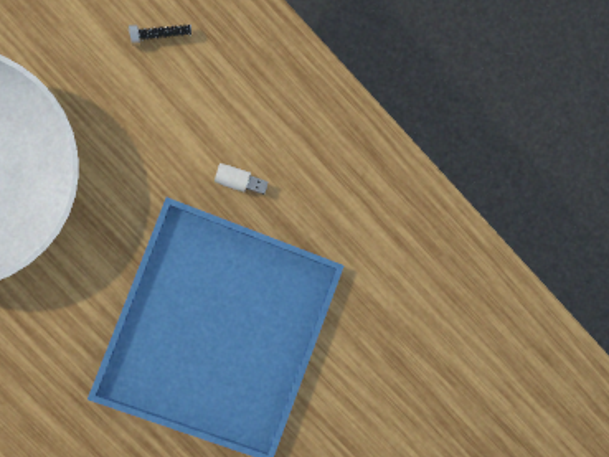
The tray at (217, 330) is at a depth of 405 millimetres.
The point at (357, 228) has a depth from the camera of 426 millimetres.
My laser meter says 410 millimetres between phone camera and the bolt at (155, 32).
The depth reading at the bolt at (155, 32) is 410 millimetres.
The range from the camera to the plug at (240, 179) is 407 millimetres.
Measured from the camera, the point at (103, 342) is 398 millimetres away.
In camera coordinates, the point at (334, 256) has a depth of 422 millimetres.
